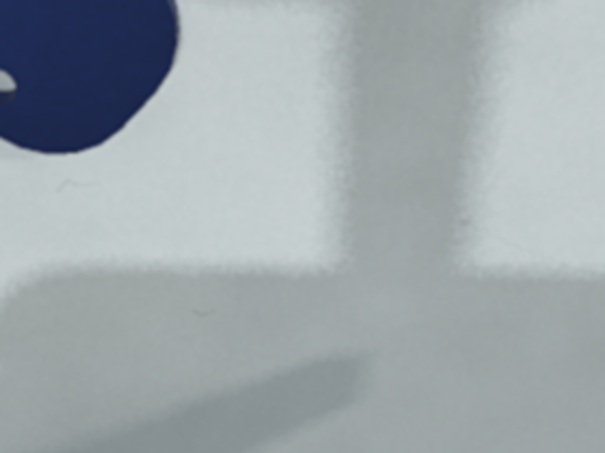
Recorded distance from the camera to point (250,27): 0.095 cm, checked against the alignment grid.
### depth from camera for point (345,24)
About 0.095 meters

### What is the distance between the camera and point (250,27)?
About 0.095 meters, going by the photo. Is 0.095 cm a typo?

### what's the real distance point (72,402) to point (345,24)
About 0.065 meters

